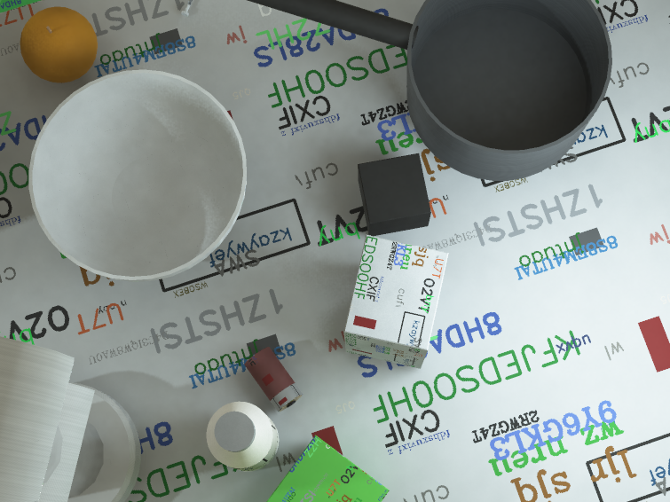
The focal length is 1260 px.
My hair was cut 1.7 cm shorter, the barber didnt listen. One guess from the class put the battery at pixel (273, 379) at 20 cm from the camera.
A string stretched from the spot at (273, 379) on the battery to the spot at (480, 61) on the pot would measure 34 cm.
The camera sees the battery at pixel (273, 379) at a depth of 106 cm.
